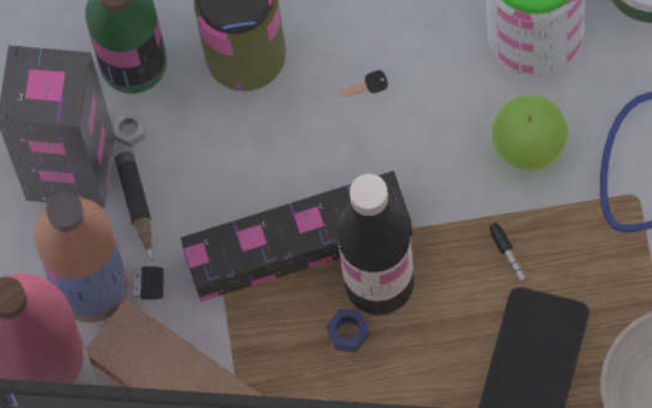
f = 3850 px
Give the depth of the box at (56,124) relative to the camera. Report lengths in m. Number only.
3.16

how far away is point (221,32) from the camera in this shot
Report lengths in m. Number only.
3.25

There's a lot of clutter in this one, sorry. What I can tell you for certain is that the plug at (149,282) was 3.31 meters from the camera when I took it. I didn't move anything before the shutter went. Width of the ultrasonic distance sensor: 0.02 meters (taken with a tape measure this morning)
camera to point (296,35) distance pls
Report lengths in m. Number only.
3.39

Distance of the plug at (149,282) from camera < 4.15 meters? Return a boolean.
true

